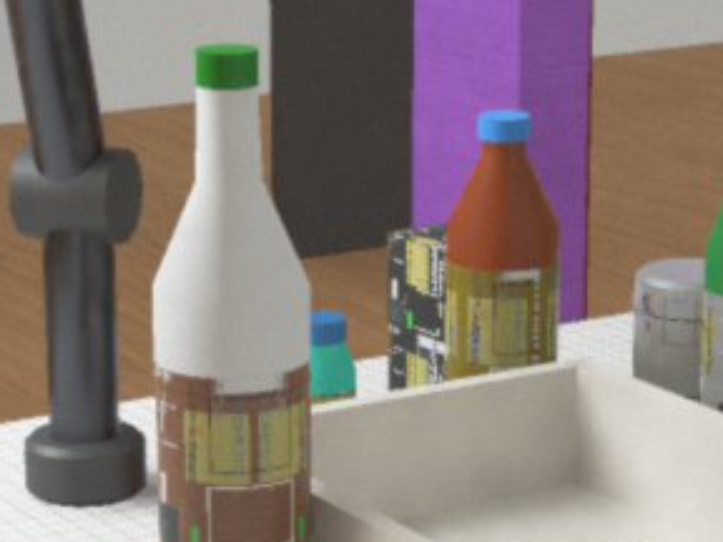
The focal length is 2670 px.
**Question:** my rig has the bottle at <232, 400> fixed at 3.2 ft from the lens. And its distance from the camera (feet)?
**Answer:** The camera is separated from the bottle at <232, 400> by 3.2 ft.

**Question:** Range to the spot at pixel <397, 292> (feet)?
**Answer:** The range from the camera to the spot at pixel <397, 292> is 4.2 ft.

